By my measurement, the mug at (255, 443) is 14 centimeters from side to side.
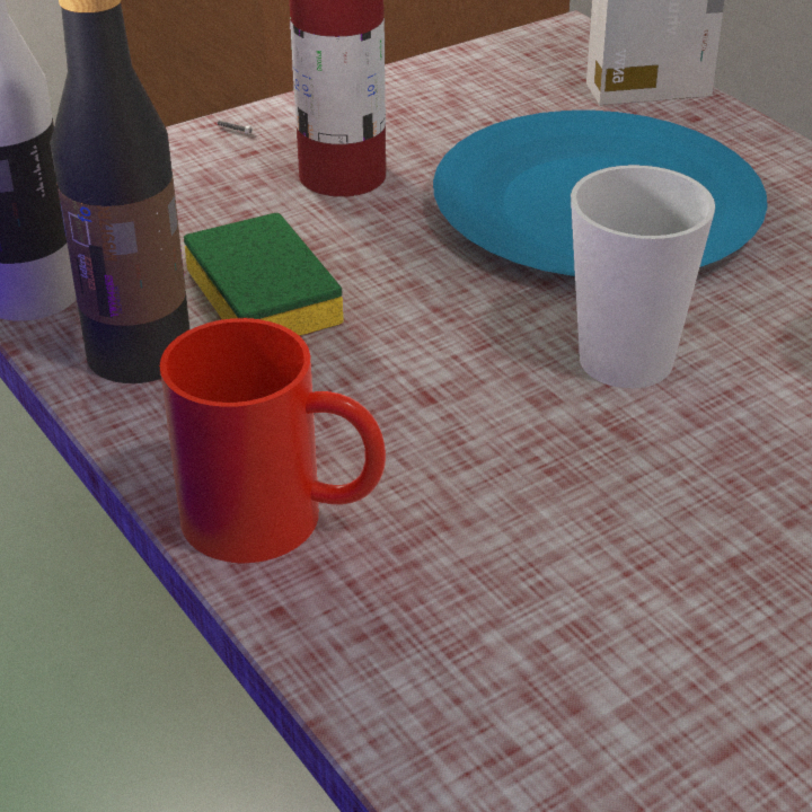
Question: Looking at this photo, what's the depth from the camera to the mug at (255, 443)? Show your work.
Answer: Real span = 14.0 cm (your figure)
Opposite edges: (170, 449), (377, 422)
Apparent span = √((377 - 170)² + (449 - 422)²) = 209 px
Focal length ≈ 1520 px
Distance = focal length × real span / apparent span = 1520 × 14.0 / 209 = 101.8 cm
